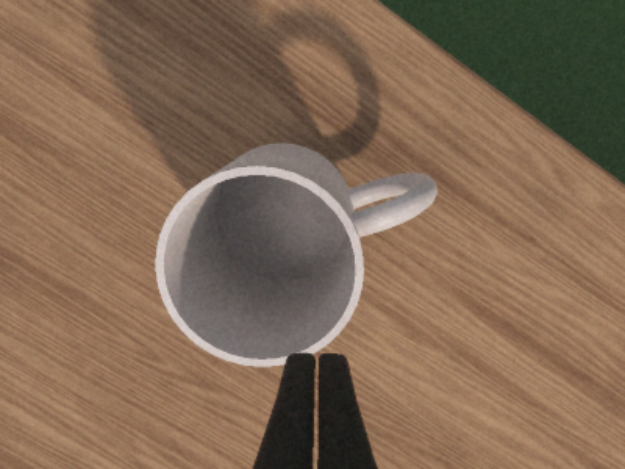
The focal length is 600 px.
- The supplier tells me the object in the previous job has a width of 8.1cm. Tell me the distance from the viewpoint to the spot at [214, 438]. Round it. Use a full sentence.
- Along the camera's viewing axis, the spot at [214, 438] is 35cm out.
